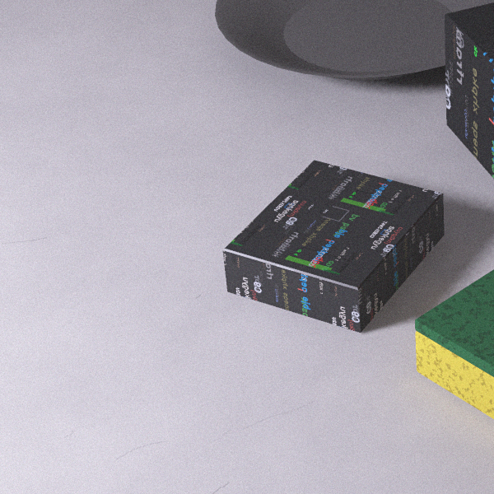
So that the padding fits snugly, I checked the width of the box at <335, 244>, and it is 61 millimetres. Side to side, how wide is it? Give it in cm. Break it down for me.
Real size = 6.1 cm (from the question)
No estimate is needed, so the answer is 6.1 cm.
